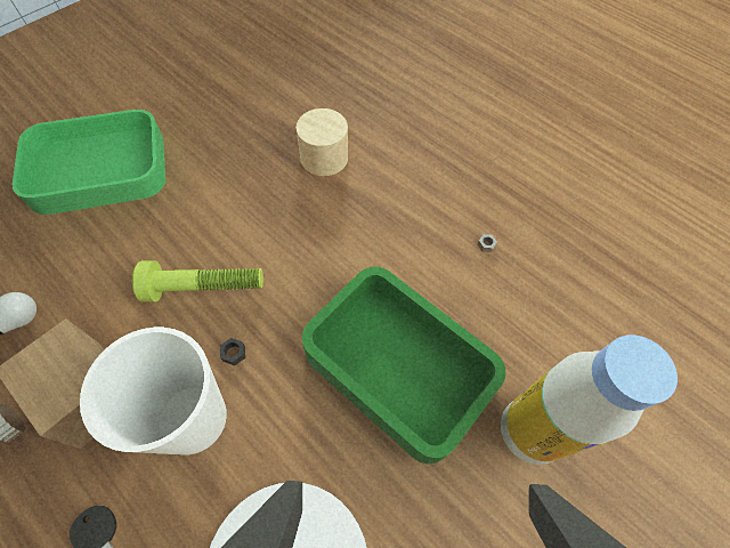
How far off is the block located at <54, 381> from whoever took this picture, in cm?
around 28.3 centimetres
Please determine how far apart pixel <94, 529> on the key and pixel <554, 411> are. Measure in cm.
around 27.5 centimetres
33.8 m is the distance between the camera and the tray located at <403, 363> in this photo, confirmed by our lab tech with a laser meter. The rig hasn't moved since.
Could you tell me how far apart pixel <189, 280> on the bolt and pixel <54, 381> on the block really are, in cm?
around 10.4 centimetres
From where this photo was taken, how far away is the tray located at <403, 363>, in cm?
33.8 m can't be right. It looks like about 33.8 centimetres.
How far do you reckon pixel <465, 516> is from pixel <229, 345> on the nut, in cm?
around 19.4 centimetres
